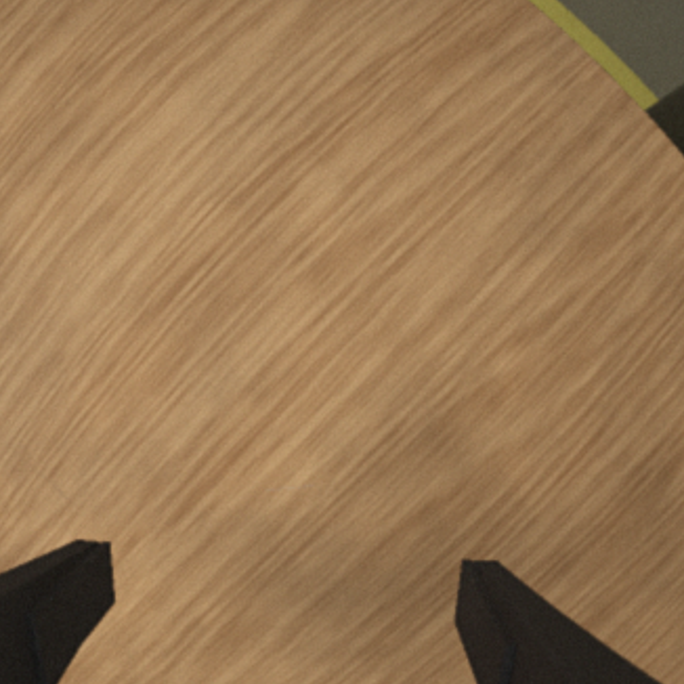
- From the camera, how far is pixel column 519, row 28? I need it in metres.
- 0.223 meters
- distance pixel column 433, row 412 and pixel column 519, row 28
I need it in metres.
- 0.169 meters
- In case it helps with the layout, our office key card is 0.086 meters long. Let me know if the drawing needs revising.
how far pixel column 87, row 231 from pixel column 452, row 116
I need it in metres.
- 0.154 meters
